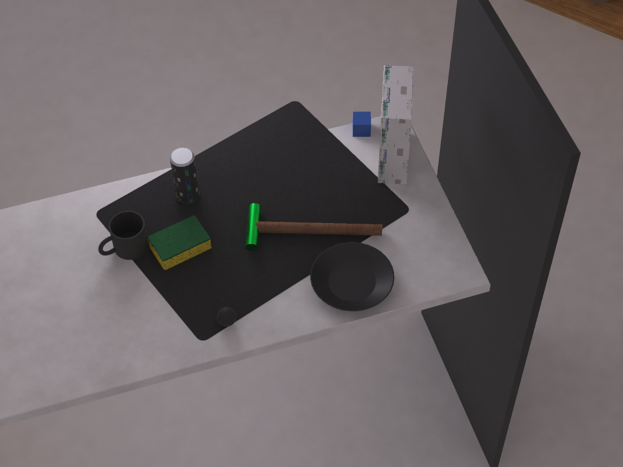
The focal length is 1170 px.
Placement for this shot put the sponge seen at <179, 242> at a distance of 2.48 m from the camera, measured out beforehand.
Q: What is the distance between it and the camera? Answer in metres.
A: 2.48 m.
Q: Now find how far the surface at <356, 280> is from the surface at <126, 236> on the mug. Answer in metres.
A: 0.51 m.
